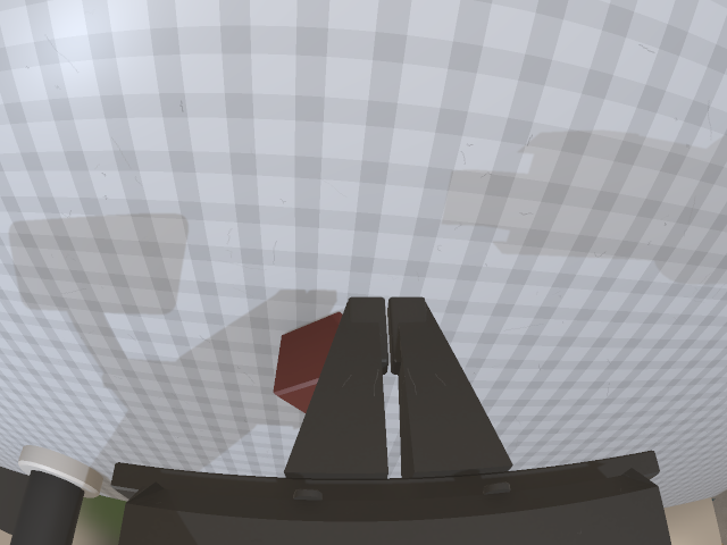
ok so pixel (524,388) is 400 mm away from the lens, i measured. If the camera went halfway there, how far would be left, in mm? 200
